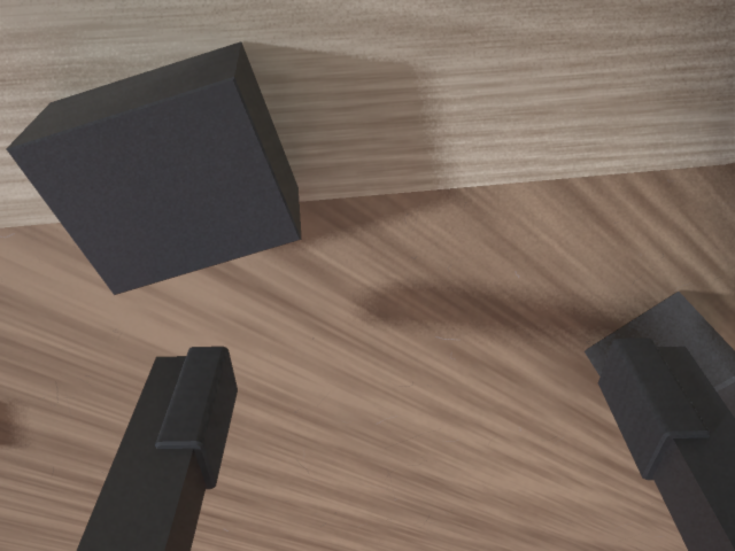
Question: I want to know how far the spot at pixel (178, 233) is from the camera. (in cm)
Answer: 10.8 cm

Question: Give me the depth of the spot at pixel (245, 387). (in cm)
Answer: 17.3 cm

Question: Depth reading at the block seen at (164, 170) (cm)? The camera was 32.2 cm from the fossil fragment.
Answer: 10 cm

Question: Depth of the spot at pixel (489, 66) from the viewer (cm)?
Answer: 12 cm

